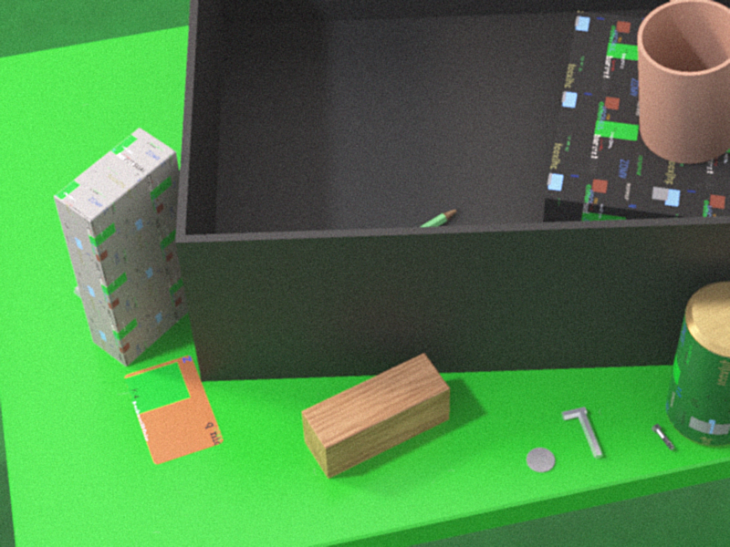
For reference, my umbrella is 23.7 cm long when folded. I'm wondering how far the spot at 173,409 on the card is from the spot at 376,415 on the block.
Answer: Around 16.4 cm
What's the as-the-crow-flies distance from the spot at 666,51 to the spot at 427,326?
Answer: Around 31.1 cm
